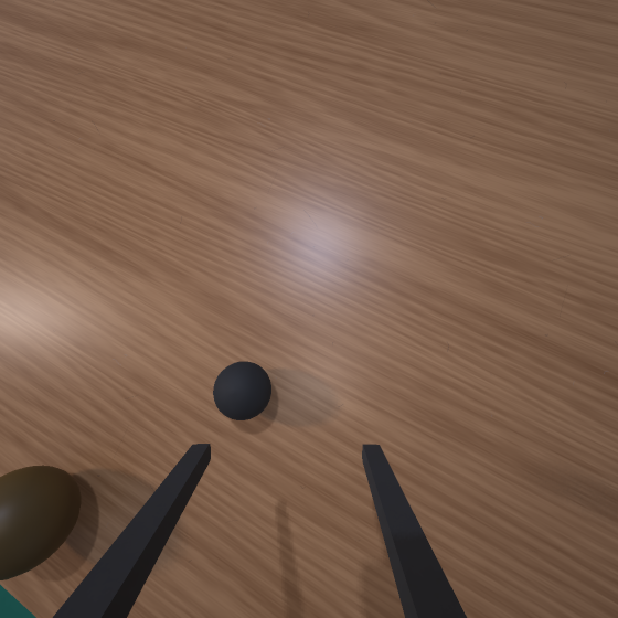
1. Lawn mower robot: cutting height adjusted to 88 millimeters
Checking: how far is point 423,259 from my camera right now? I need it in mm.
I'd estimate 253 millimeters.
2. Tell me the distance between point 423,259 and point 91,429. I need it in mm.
roughly 315 millimeters
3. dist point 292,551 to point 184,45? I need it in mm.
About 498 millimeters.
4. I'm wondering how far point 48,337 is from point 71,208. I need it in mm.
approx 131 millimeters
